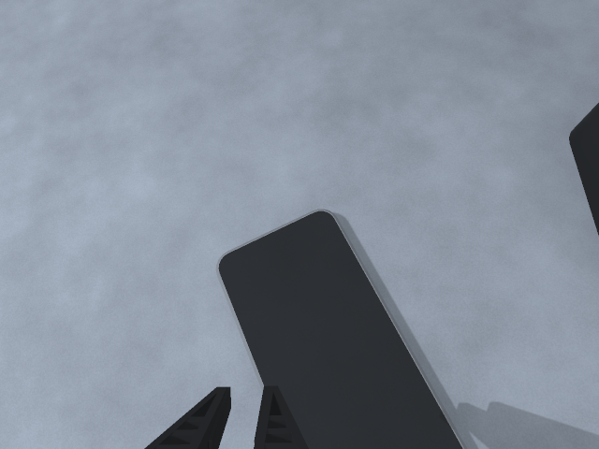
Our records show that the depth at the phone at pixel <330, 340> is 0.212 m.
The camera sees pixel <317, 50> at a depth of 0.304 m.
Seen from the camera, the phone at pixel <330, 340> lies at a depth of 0.212 m.
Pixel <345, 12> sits 0.316 m from the camera.
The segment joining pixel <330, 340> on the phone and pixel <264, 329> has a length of 0.039 m.
